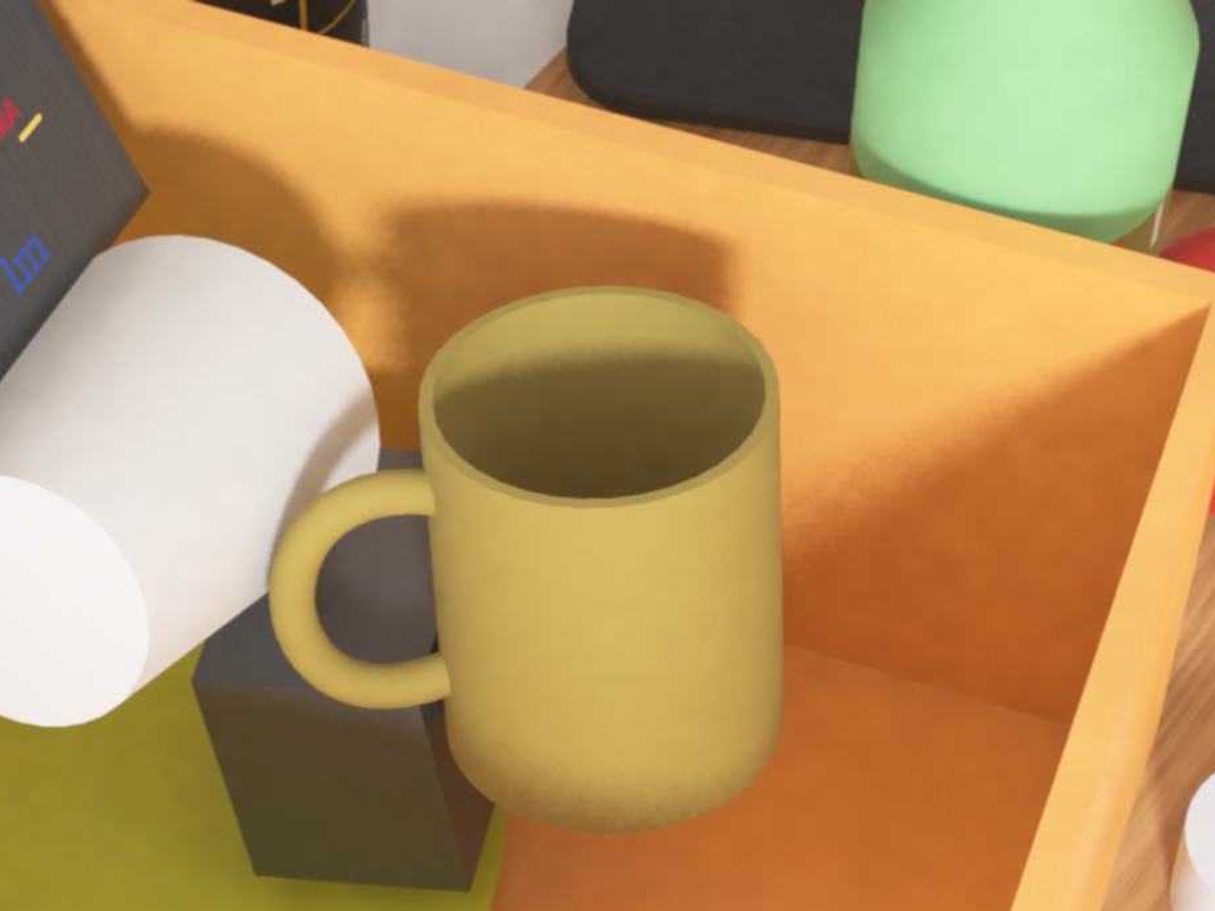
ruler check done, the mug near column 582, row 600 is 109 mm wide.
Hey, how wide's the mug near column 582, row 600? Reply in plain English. 109 mm wide.
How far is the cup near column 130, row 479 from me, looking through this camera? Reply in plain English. The camera is 805 mm from the cup near column 130, row 479.
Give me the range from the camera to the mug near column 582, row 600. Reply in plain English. 816 mm.
